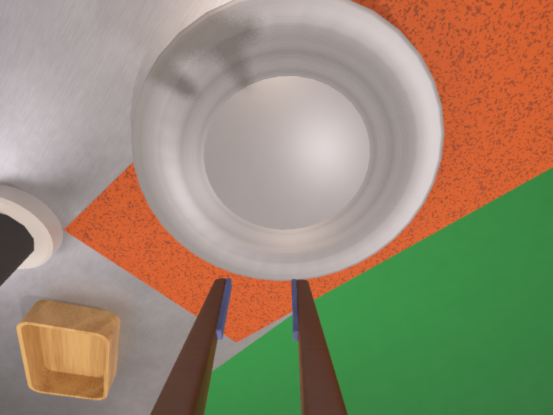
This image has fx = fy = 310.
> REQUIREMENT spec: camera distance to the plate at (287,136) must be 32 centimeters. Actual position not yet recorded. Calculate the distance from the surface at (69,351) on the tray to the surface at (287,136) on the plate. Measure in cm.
about 42 centimeters
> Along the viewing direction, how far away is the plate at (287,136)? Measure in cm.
about 27 centimeters
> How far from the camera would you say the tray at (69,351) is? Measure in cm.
about 43 centimeters
